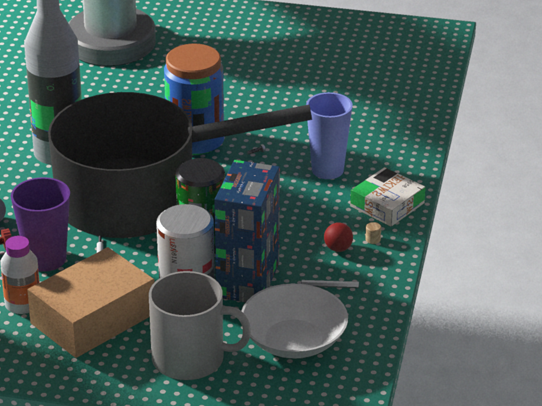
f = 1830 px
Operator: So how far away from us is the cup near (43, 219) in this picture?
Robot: 2.41 meters.
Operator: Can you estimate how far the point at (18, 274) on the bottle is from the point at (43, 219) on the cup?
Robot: 0.09 meters.
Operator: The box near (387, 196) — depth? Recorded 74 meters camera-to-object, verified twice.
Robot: About 2.56 meters, going by the photo. Is 74 meters a typo?
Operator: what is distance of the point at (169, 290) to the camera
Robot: 2.31 meters.
